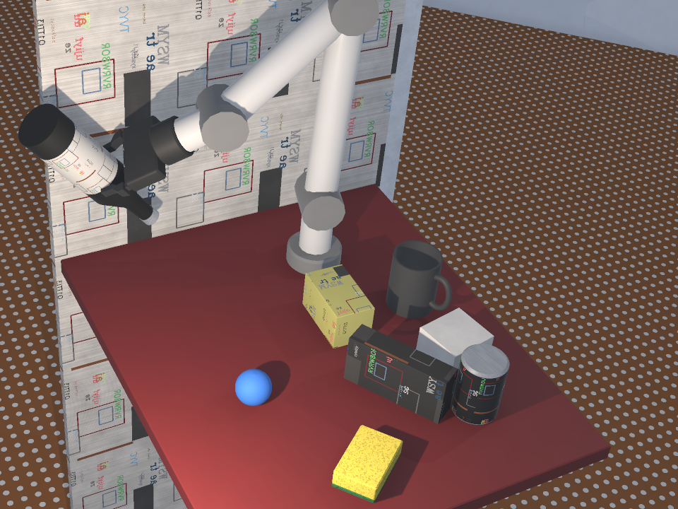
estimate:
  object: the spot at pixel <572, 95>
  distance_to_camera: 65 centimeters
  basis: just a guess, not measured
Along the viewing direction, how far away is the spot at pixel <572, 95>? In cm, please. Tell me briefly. Approximately 436 centimeters.
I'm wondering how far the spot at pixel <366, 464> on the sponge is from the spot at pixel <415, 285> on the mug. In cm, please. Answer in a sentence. They're about 37 centimeters apart.
